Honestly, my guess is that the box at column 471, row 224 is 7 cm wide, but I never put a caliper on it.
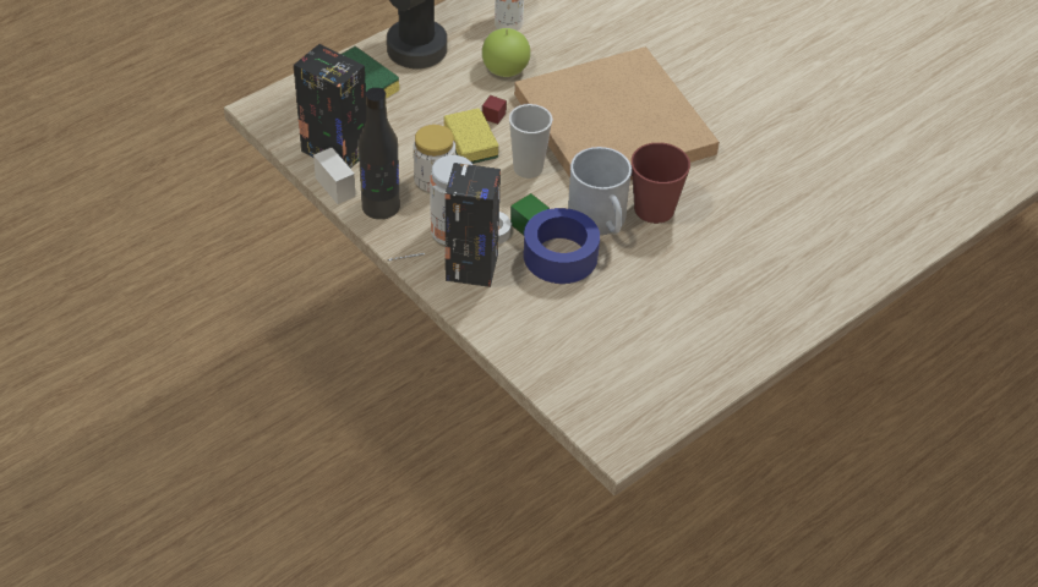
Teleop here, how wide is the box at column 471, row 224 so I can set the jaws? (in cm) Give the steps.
Distance ≈ 229.6 cm
Edges: (446, 224), (498, 225)
Size in the image = √((498 - 446)² + (225 - 224)²) = 52 px
Focal length ≈ 1600 px
Actual size = distance · size in the image / focal length = 229.6 · 52 / 1600 = 7.5 cm
